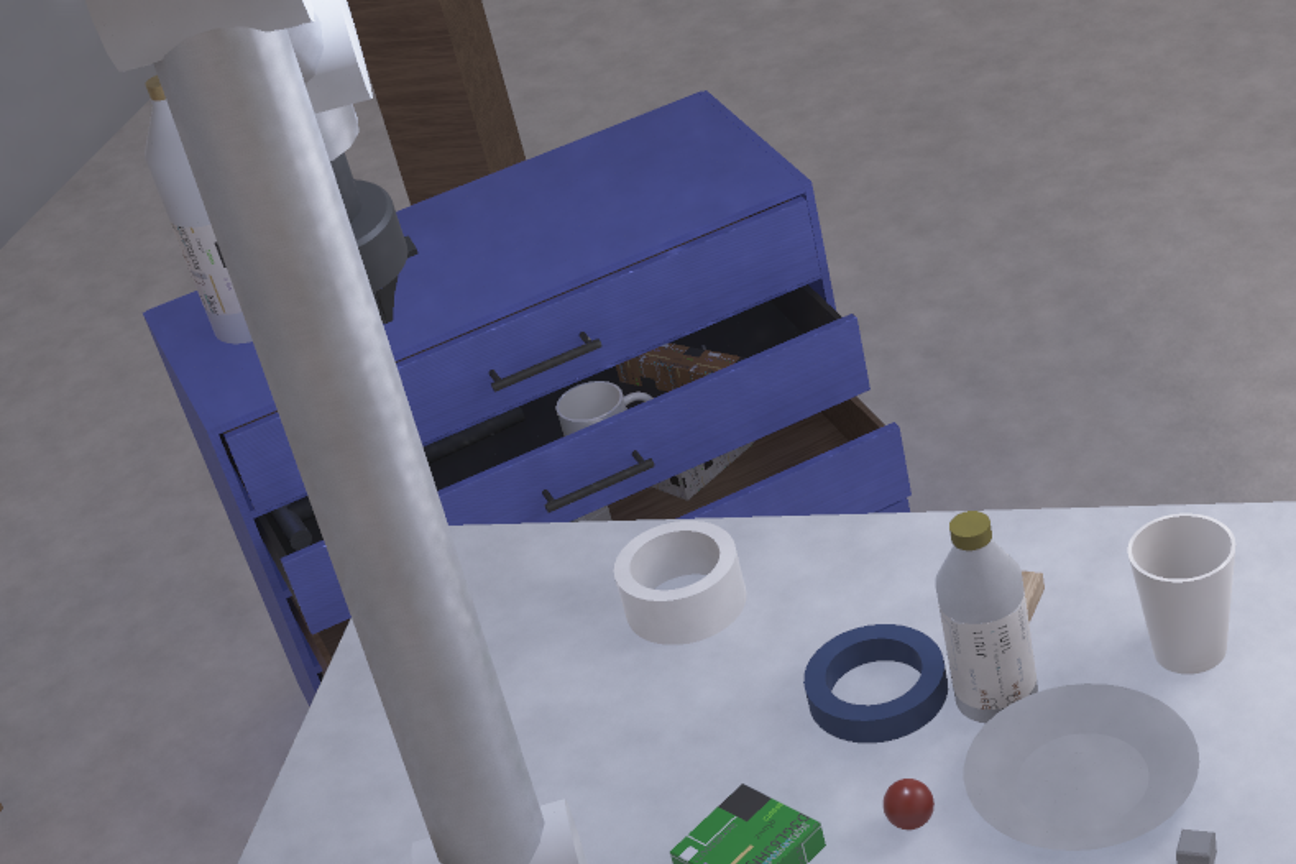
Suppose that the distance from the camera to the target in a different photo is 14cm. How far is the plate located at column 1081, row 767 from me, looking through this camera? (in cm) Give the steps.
Physical size ≈ 16.9 cm
Edges: (965, 767), (1198, 767)
Size in the image = 1198 − 965 = 233 px
Focal length ≈ 2320 px
Depth = focal length × physical size ÷ size in the image = 2320 × 16.9 ÷ 233 = 168.3 cm
